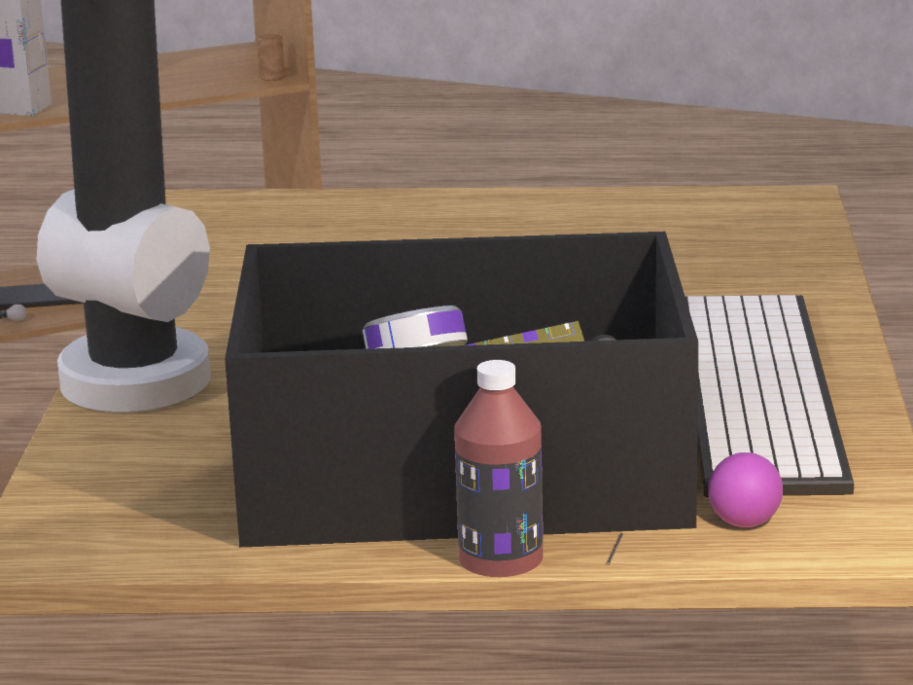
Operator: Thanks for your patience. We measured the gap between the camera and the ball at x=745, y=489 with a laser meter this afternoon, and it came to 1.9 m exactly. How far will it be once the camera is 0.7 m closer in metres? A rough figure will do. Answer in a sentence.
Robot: It works out to 1.2 m.
